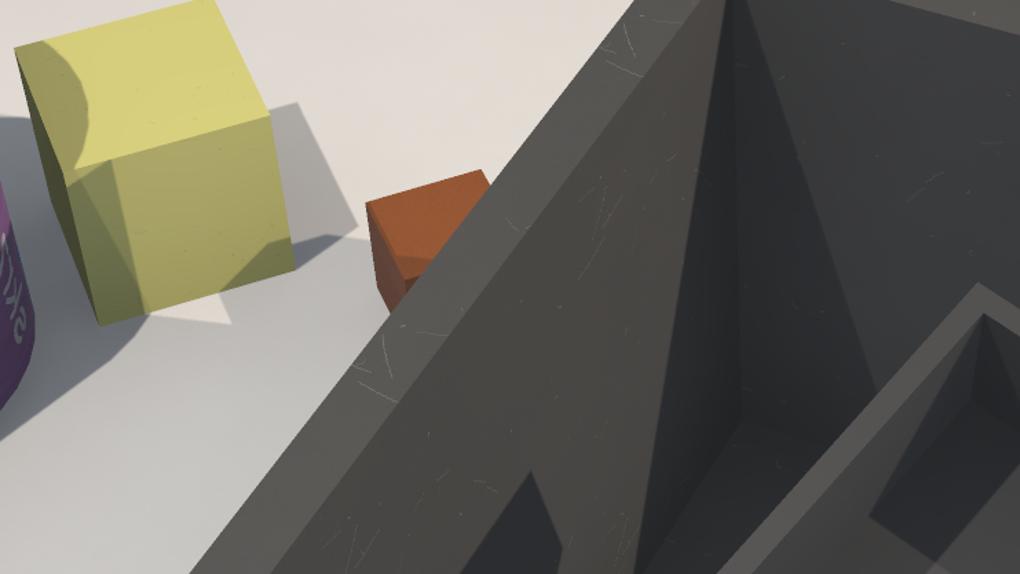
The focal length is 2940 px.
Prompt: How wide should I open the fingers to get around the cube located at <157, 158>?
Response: I'd say 5 centimeters.

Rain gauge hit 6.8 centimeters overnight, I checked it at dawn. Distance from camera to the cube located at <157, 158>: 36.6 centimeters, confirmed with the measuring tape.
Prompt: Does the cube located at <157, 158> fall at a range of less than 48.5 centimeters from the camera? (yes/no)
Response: Yes.

